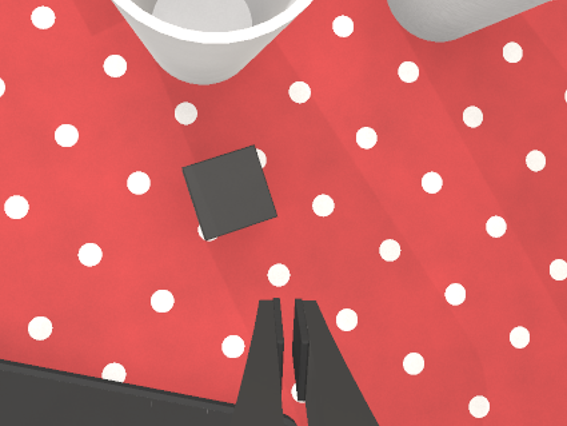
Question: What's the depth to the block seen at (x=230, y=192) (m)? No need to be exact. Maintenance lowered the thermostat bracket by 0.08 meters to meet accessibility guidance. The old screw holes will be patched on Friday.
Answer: About 0.21 meters

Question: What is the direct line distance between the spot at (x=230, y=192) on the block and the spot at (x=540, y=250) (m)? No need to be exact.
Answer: About 0.15 meters

